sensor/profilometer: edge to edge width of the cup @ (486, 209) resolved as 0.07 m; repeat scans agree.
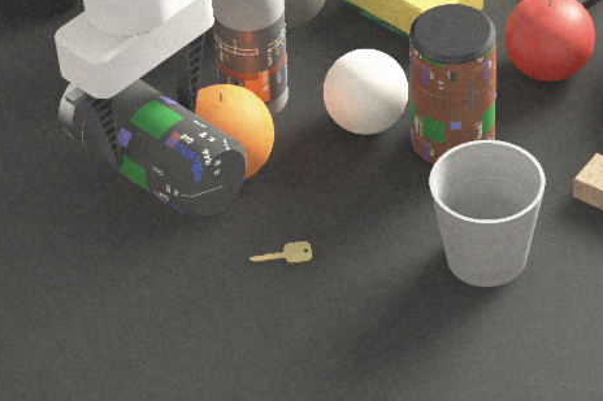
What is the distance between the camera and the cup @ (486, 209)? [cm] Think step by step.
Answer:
Actual size ≈ 7.0 cm (your figure)
Opposite edges: (437, 213), (537, 213)
Size in the image = 537 - 437 = 100 px
Focal length ≈ 3740 px
Depth = focal length * actual size / size in the image = 3740 * 7.0 / 100 = 261.8 cm
